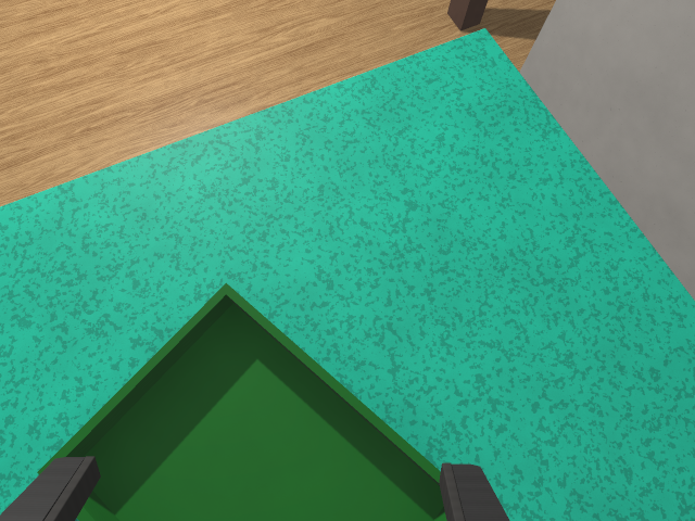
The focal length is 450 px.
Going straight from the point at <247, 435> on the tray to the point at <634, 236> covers 38.7 centimeters.
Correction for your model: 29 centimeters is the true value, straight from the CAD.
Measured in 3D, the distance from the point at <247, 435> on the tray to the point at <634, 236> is 29 centimeters.
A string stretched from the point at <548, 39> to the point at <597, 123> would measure 9.3 centimeters.
